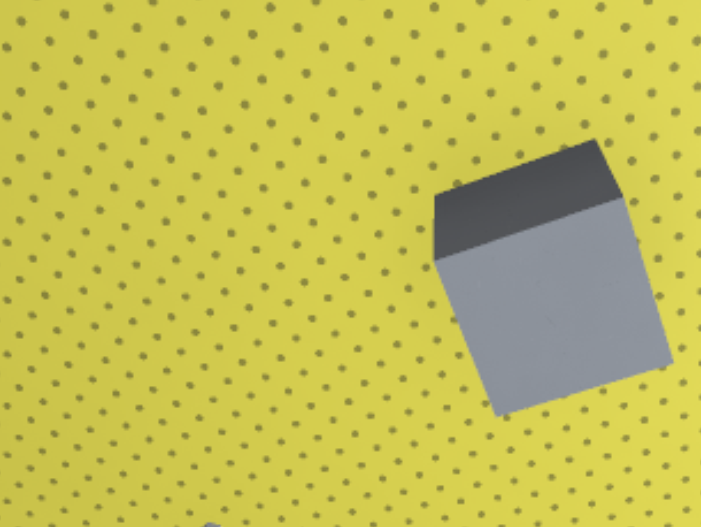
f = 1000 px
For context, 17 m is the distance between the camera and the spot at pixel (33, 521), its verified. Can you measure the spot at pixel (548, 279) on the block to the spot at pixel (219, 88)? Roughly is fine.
Approximately 5 in.
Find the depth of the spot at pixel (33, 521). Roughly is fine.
That 17 m doesn't fit this picture. I'd estimate 17 in.
